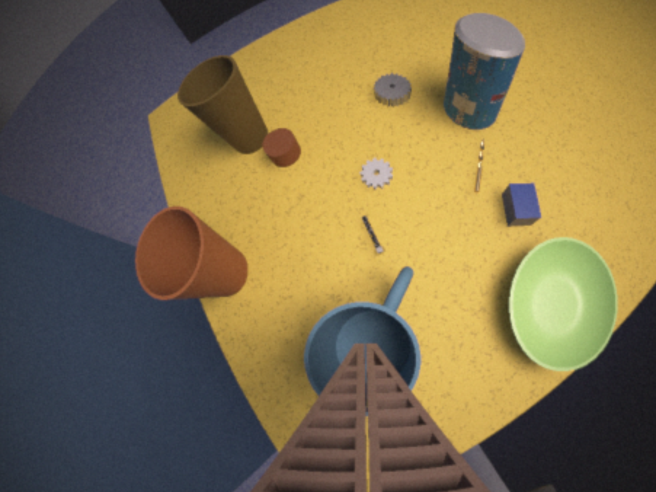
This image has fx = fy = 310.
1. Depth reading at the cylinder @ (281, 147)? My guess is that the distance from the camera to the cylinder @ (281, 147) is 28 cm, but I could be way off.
approx. 32.1 cm
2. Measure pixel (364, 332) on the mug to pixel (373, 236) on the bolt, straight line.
approx. 9.2 cm
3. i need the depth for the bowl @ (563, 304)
approx. 24 cm
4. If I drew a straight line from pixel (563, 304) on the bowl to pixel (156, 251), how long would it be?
approx. 39.7 cm
